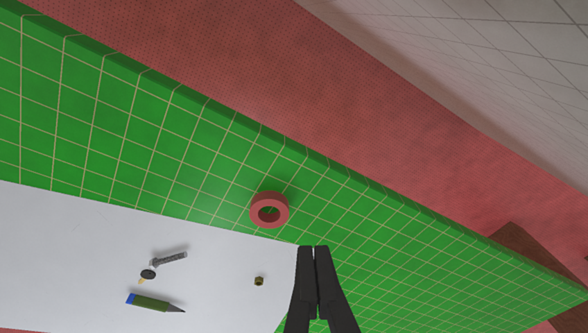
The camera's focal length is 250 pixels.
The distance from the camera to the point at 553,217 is 1283 mm.
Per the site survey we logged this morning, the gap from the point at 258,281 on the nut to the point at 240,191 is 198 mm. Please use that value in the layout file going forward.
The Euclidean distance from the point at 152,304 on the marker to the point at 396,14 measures 573 mm.
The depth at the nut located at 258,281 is 444 mm.
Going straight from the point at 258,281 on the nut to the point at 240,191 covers 198 mm.
